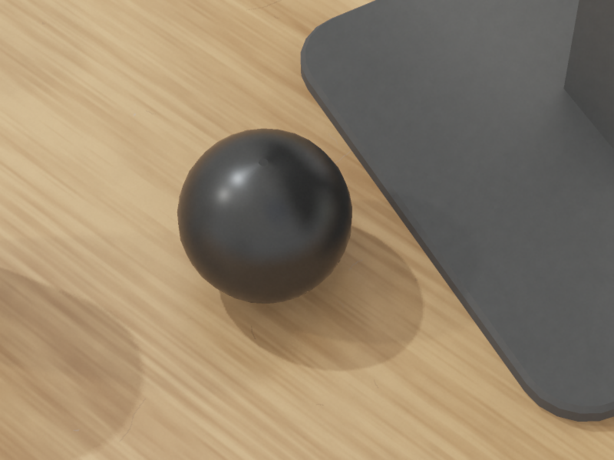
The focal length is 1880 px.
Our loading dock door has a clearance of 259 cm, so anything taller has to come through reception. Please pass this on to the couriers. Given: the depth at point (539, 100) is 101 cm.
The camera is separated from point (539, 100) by 101 cm.
